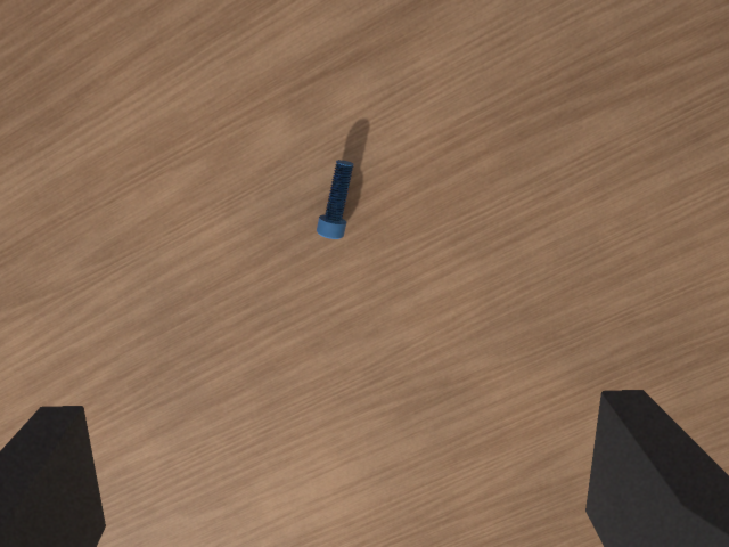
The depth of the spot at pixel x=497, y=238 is 22.3 centimetres.
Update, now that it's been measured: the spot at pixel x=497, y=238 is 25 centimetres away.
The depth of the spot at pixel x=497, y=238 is 25 centimetres.
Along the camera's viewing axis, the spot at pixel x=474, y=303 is 26 centimetres out.
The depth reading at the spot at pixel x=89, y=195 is 24.7 centimetres.
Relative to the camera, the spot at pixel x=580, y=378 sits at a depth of 27 centimetres.
